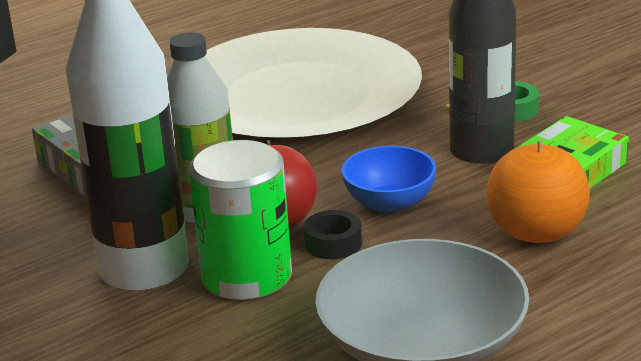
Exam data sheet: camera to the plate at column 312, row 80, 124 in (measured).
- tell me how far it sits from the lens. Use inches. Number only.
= 124
